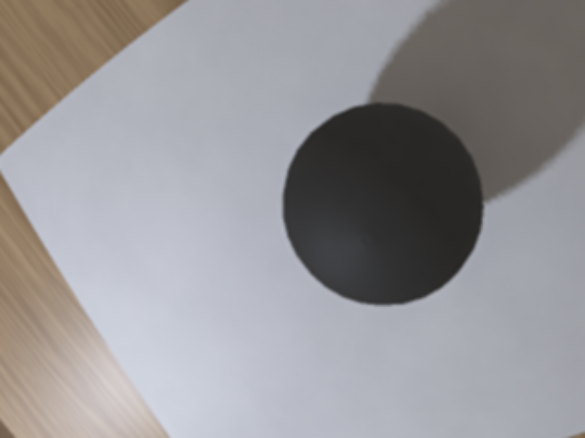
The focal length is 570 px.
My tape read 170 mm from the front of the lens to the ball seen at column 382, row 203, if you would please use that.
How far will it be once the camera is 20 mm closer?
It works out to 150 mm.
